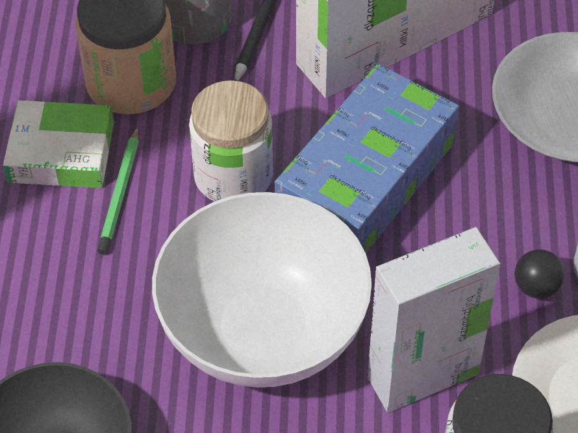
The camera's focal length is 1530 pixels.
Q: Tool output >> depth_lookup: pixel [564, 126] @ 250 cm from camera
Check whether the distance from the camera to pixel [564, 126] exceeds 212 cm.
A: Yes.
